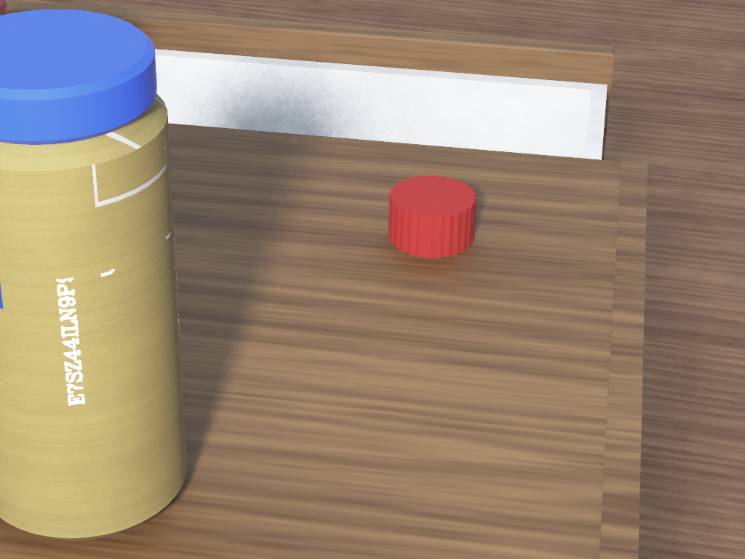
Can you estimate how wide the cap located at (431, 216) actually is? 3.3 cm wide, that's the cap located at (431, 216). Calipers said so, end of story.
3.3 cm.

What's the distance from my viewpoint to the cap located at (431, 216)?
Approximately 61.3 cm.

